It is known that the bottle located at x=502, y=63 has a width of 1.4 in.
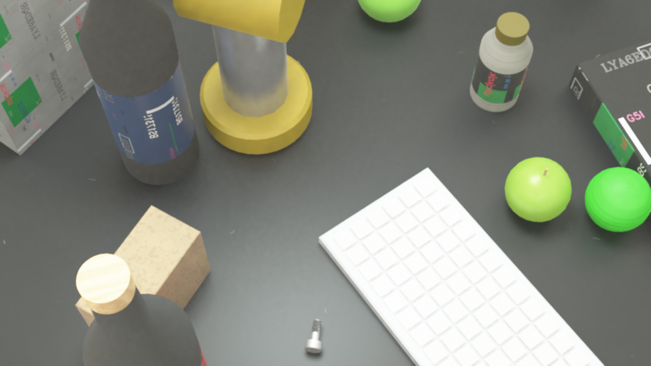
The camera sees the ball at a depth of 23.1 in.
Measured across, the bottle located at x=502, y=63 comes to 1.4 in.
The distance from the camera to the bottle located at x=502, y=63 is 24.4 in.
